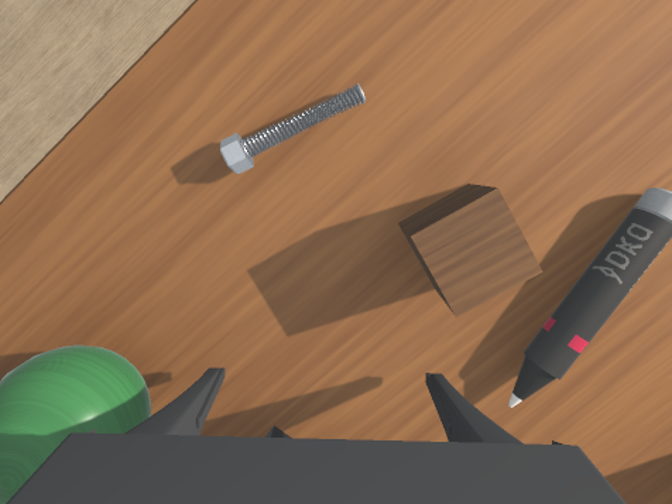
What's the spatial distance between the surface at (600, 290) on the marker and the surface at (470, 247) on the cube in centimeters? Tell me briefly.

About 6 cm apart.

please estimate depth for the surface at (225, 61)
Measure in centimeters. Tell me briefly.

About 15.6 cm.

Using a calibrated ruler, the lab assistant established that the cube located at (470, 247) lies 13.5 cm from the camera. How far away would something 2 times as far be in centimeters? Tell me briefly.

That comes to 27 cm.

